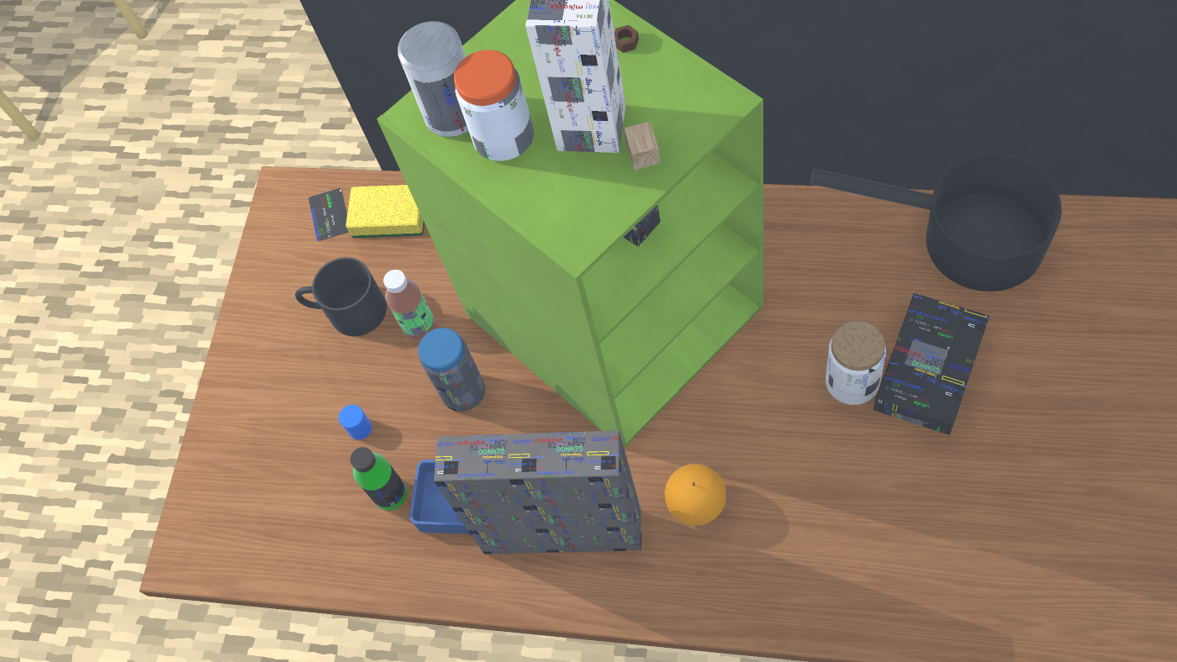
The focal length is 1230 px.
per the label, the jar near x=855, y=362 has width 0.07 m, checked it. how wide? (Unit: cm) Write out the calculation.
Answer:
Real span = 7.0 cm, as given
There's nothing to calculate: the width is 7.0 cm.
